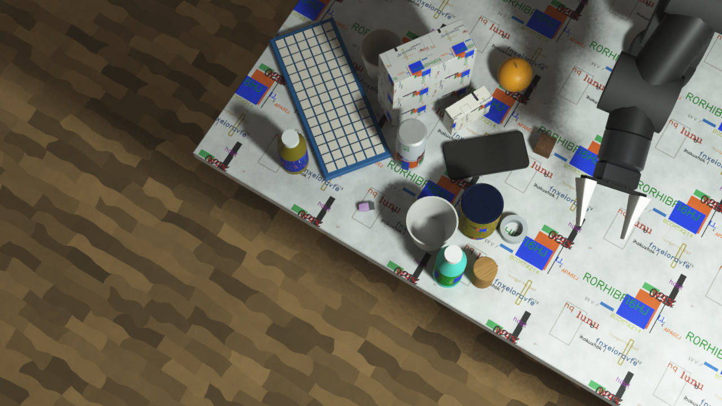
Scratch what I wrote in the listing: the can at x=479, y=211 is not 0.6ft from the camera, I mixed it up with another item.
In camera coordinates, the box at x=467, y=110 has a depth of 6.4ft.
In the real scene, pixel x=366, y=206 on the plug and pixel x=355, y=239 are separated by 0.2ft, point to point.
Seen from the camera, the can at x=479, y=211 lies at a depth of 6.1ft.
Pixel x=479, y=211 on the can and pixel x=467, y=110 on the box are 0.7ft apart.
